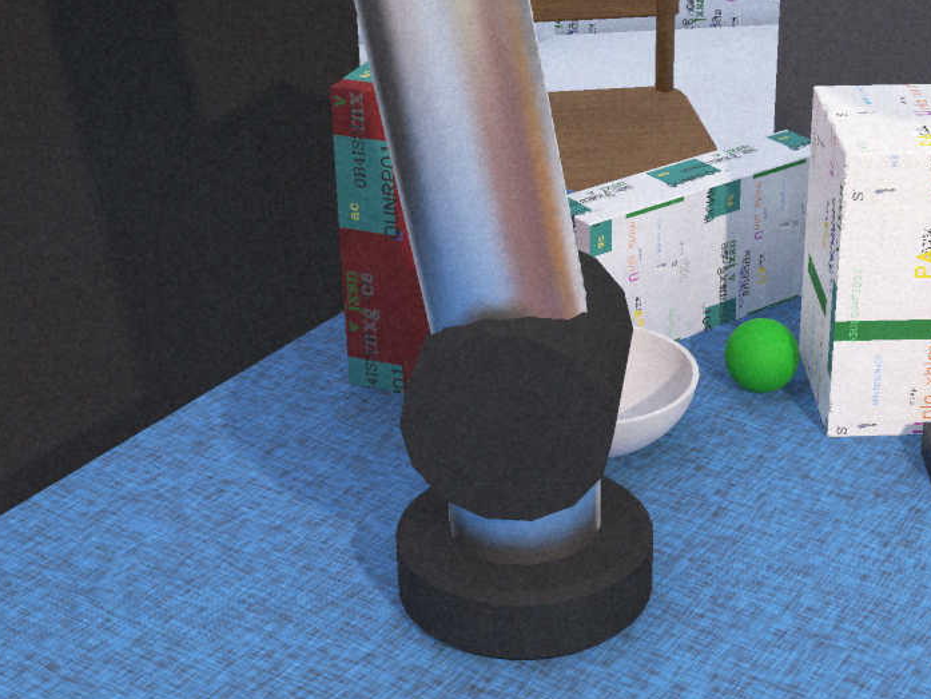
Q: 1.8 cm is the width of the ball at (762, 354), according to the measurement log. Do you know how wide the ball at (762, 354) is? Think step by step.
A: Actual size ≈ 1.8 cm (your figure)
No estimate is needed, so the answer is 1.8 cm.
